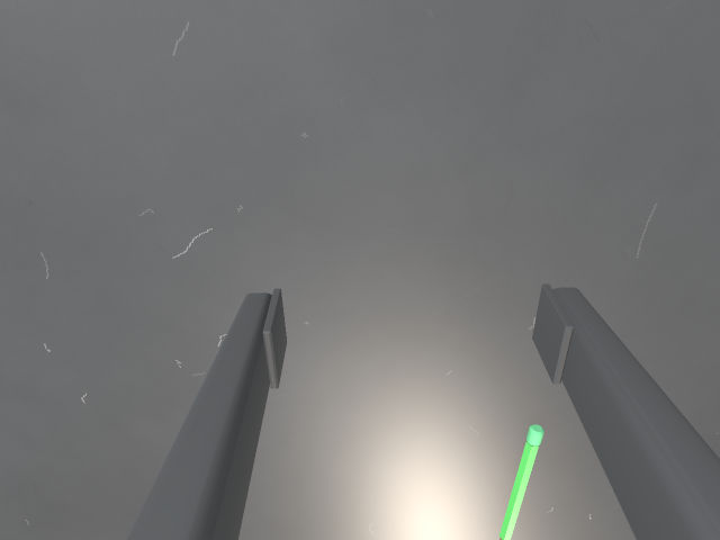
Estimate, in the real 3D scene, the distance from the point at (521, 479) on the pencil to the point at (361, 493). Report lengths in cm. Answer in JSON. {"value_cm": 8.2}
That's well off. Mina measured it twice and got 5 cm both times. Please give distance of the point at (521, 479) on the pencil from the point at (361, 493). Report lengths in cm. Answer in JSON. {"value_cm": 5}
